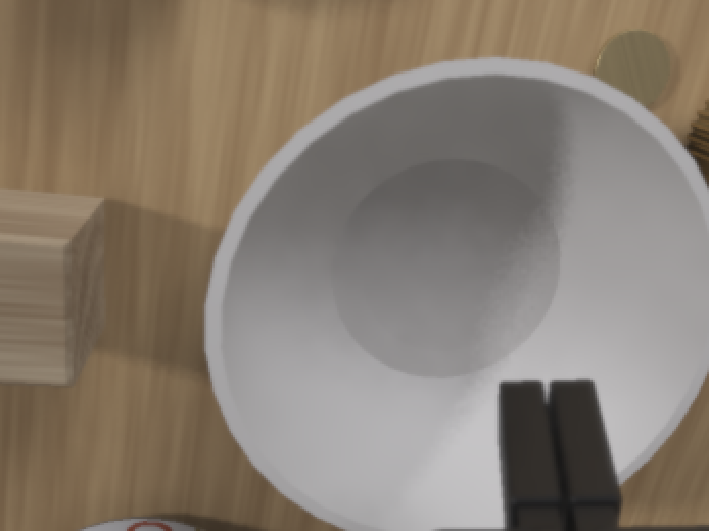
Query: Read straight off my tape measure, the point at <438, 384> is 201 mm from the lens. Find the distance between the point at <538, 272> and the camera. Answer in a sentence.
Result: Relative to the camera, the point at <538, 272> sits at a depth of 194 mm.
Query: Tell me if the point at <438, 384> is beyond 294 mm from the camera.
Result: nope
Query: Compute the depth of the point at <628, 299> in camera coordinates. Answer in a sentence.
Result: The distance between the lens and the point at <628, 299> is 183 mm.
